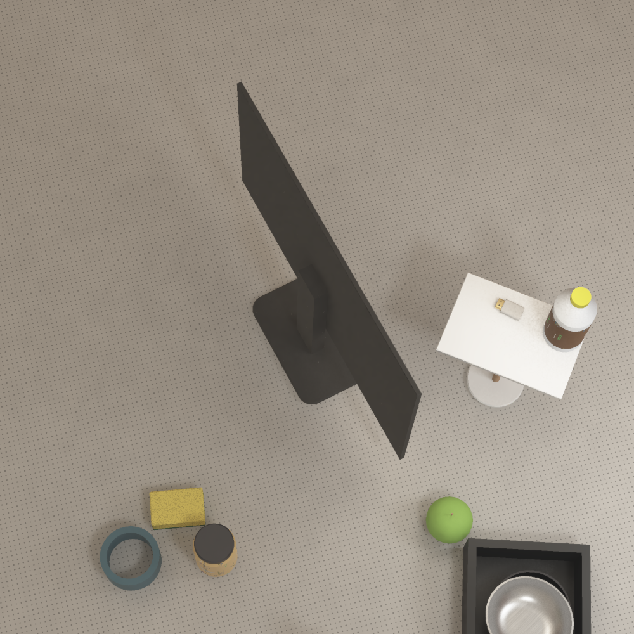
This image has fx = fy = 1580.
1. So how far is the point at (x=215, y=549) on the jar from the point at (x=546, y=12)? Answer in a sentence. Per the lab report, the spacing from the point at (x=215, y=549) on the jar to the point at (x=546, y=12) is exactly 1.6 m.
I get 1.6 m.
